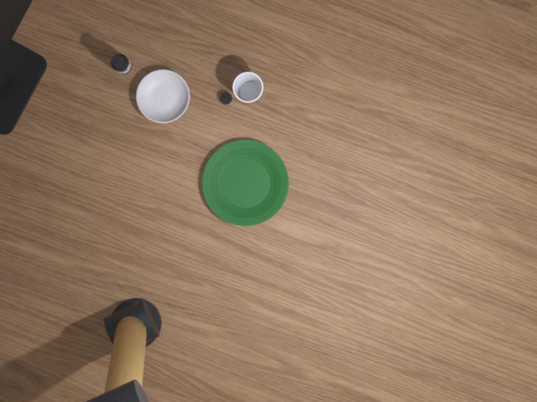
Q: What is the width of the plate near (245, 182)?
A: 0.7 ft
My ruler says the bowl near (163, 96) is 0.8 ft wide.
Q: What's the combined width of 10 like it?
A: 8 ft
